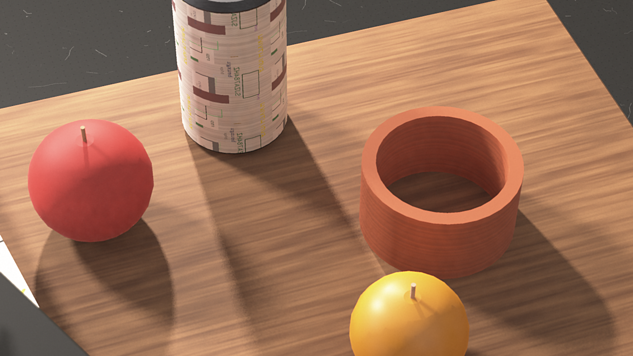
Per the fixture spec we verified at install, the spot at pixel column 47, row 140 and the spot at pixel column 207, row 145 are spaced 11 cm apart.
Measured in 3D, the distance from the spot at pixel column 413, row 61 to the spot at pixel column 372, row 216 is 16.5 cm.
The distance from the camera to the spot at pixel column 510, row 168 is 80.5 cm.
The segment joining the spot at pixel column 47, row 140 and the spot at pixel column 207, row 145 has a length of 11 cm.
